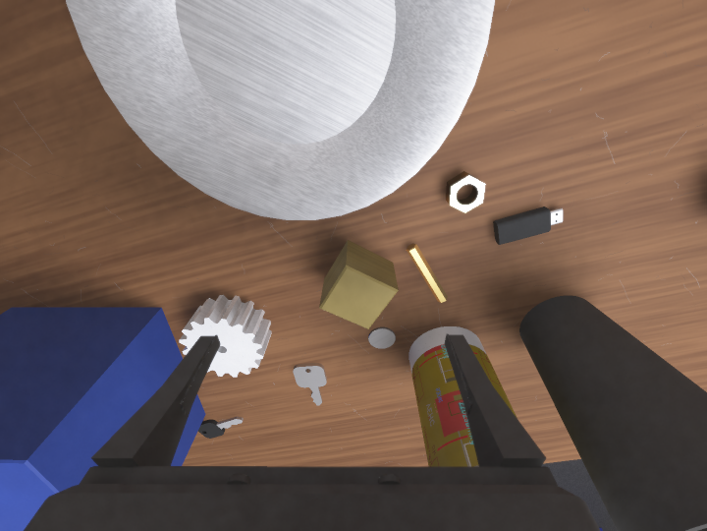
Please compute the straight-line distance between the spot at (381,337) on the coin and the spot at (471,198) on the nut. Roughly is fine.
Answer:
About 0.1 m
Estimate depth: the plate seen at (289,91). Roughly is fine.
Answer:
About 0.13 m
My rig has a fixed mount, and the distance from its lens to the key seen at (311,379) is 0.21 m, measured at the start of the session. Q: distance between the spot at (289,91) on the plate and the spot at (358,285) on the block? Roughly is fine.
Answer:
About 0.09 m
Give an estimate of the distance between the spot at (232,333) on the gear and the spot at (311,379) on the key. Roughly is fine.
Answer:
About 0.07 m
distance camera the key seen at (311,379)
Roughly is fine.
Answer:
0.21 m
